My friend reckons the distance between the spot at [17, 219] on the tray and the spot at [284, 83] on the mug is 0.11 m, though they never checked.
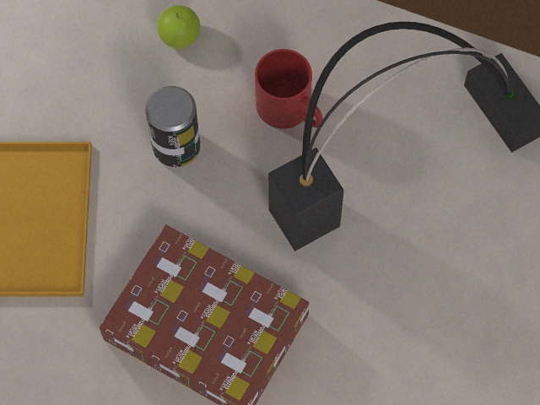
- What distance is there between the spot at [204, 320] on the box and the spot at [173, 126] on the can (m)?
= 0.25
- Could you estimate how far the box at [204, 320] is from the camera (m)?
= 1.83
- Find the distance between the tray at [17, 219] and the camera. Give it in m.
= 1.94
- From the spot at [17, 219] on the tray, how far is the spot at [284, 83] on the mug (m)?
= 0.41
